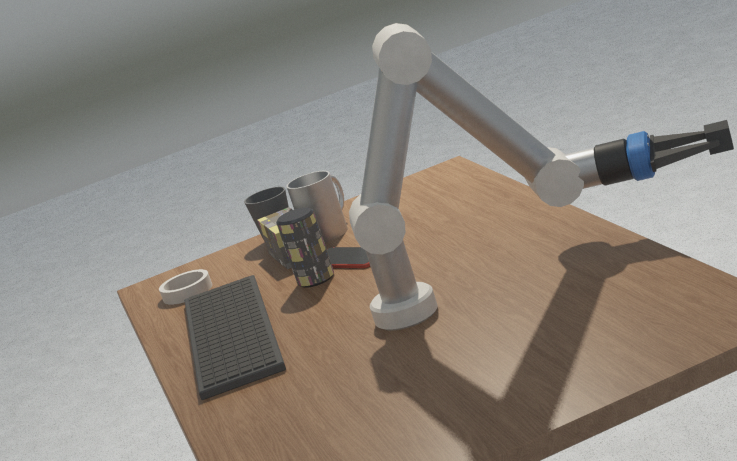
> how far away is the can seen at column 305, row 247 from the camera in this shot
2.15 m
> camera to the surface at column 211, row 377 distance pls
1.9 m
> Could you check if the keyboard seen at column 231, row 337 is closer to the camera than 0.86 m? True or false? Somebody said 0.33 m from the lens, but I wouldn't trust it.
false
